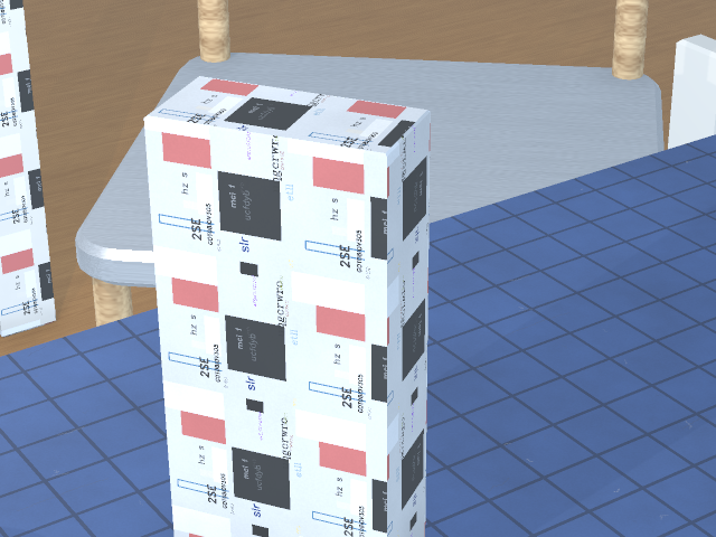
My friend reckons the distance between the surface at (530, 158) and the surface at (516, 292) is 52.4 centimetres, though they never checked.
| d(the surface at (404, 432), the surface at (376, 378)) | 3.6 centimetres. |
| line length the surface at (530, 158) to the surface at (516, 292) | 54.5 centimetres. |
